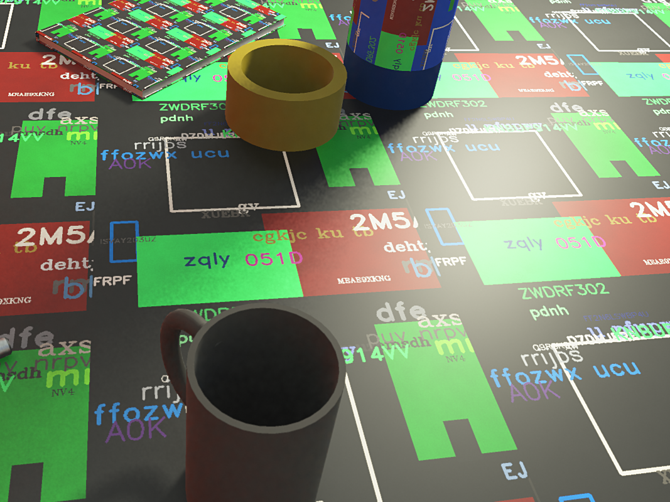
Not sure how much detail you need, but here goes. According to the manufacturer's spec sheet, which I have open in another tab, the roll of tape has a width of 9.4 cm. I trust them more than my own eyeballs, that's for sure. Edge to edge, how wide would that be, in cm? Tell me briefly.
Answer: Width-wise, the roll of tape comes in at 9.4 cm.
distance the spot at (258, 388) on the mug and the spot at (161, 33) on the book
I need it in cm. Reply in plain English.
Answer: Straight-line distance, the spot at (258, 388) on the mug to the spot at (161, 33) on the book: 42.9 cm.
